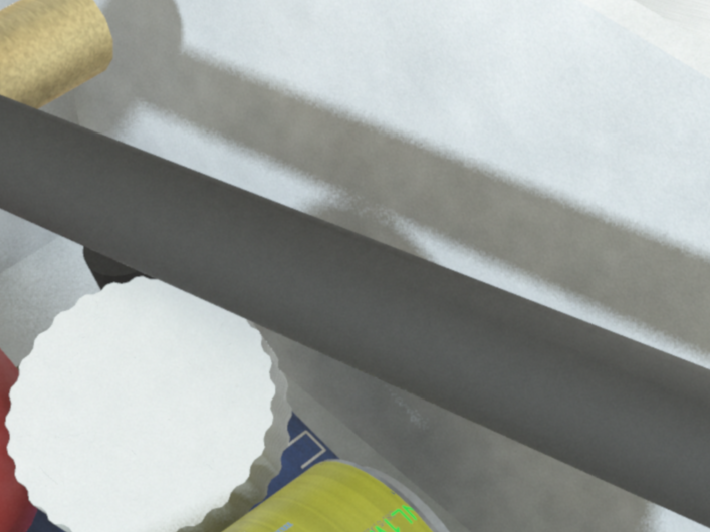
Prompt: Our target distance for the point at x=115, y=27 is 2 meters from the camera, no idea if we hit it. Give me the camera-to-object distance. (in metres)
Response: ~0.494 meters.

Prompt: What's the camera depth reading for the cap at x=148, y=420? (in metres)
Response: ~0.334 meters.

